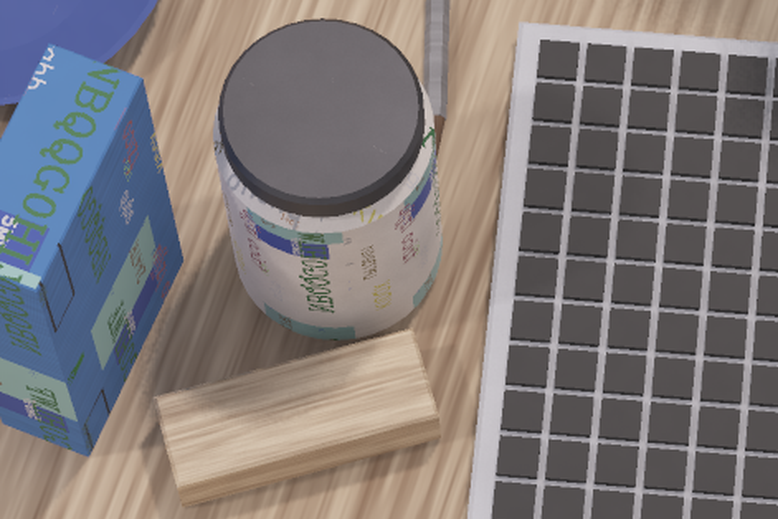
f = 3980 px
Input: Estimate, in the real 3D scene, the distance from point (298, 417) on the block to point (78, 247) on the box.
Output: 0.14 m
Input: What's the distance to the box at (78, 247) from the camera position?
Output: 1.43 m
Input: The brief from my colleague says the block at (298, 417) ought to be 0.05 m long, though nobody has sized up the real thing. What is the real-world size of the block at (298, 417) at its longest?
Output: 0.1 m
